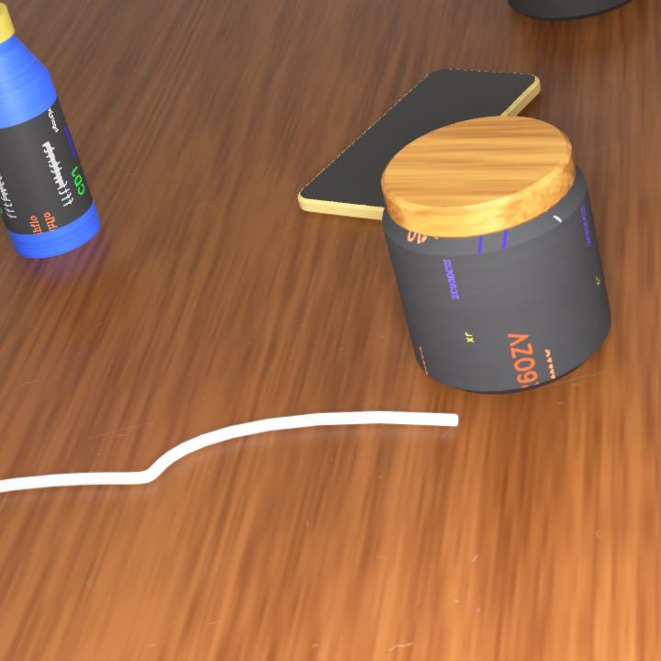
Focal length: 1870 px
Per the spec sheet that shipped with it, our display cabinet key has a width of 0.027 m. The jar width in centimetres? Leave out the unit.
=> 8.7
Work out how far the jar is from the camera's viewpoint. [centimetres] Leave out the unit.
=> 76.9
